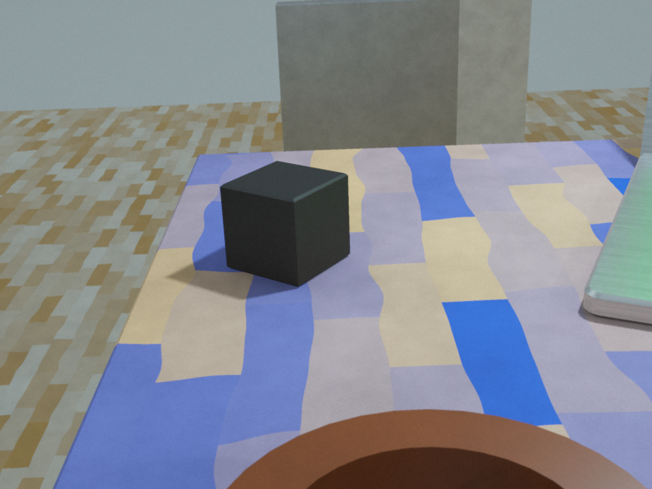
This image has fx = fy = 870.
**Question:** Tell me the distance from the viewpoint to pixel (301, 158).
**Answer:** 0.631 m

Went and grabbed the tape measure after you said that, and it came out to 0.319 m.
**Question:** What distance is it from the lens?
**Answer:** 0.319 m

